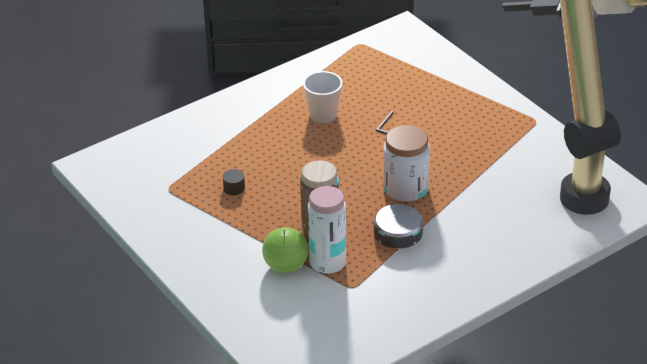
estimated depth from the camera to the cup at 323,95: 2.9 metres.
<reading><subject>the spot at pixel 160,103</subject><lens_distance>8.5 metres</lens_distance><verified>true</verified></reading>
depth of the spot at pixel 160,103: 8.5 metres.
